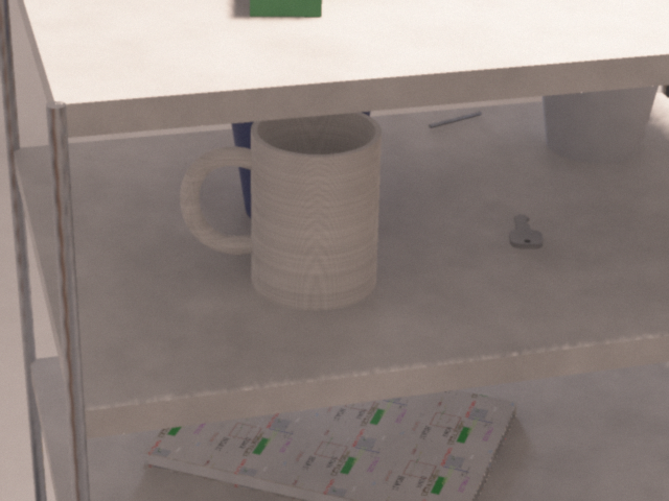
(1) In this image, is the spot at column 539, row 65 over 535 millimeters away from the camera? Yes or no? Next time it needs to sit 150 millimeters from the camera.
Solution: Yes.
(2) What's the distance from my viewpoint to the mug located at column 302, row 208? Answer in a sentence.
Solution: Along the camera's viewing axis, the mug located at column 302, row 208 is 815 millimeters out.
